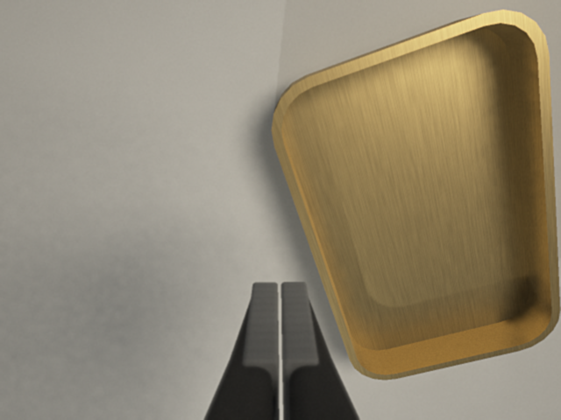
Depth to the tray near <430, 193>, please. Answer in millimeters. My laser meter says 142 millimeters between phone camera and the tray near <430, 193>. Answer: 142
